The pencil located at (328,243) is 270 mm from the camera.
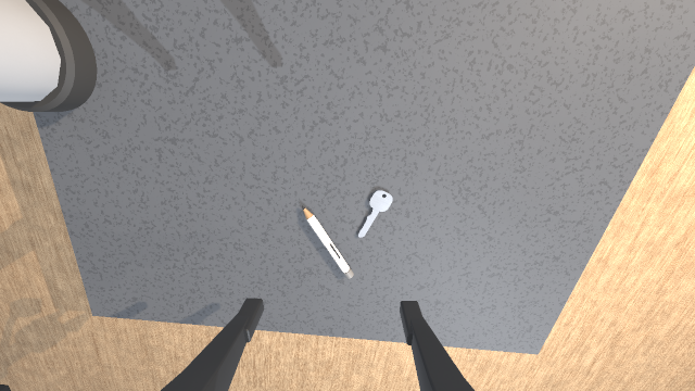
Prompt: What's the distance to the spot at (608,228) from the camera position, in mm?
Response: 1230 mm

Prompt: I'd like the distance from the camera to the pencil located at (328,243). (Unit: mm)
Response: 270 mm

